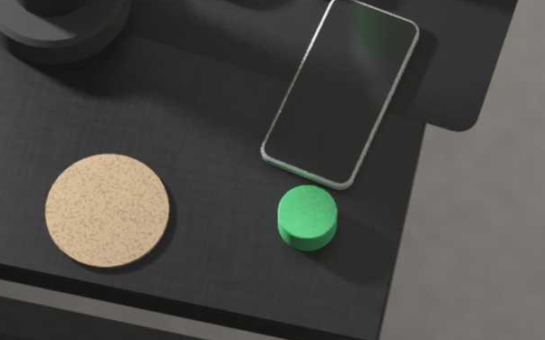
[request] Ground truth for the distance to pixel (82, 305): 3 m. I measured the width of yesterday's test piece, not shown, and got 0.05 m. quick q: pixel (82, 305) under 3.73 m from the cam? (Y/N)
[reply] Y
